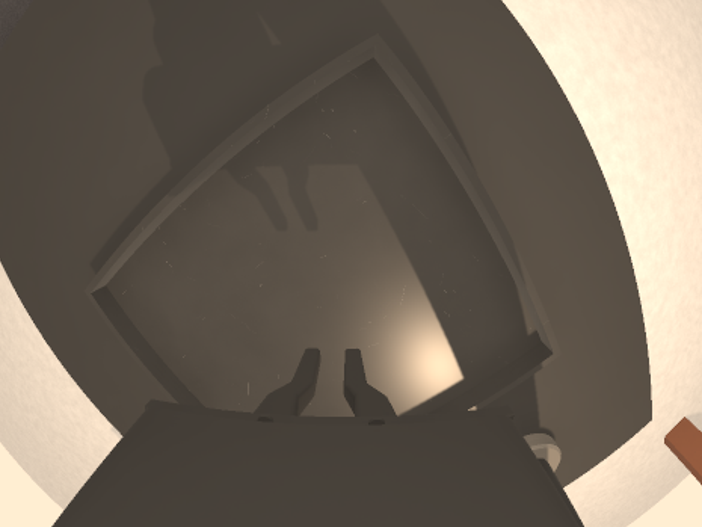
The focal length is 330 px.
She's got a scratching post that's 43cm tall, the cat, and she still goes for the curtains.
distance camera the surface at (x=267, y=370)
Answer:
approx. 24.6cm
